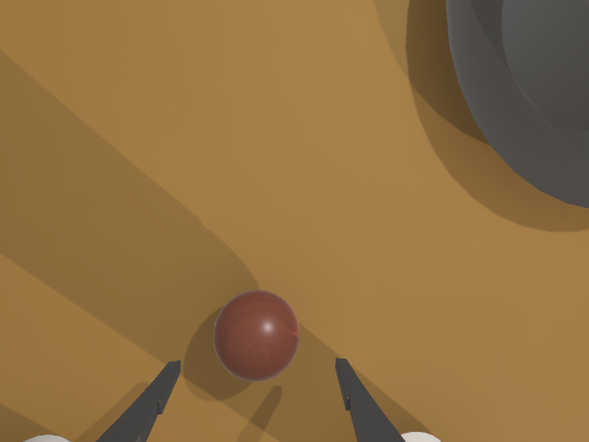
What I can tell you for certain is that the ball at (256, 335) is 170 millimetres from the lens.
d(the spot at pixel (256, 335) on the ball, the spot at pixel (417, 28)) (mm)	189
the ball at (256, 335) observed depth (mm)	170
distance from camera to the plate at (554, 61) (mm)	224
